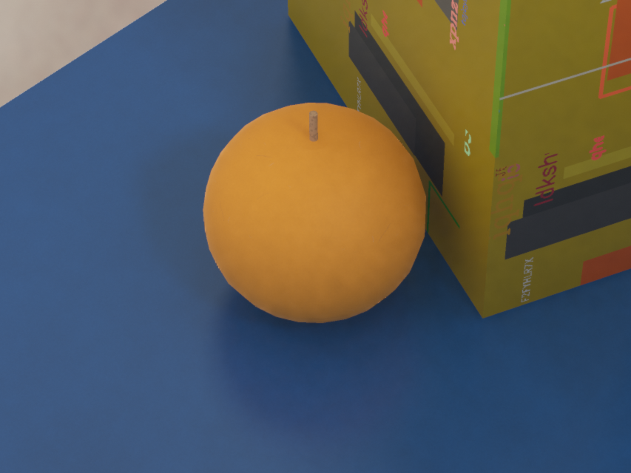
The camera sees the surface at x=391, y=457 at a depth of 58 centimetres.
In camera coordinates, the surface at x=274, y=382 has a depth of 60 centimetres.
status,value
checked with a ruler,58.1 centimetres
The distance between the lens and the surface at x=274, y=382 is 58.1 centimetres.
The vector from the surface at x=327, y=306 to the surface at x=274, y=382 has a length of 3.1 centimetres.
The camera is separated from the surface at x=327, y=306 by 56.8 centimetres.
